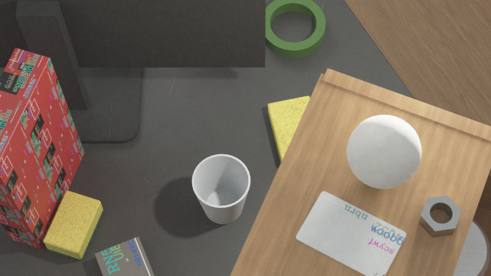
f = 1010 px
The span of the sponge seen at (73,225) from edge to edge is 62 mm.
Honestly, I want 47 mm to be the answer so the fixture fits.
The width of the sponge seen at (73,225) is 62 mm.
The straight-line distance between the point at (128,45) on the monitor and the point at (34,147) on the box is 220 mm.
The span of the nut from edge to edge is 32 mm.
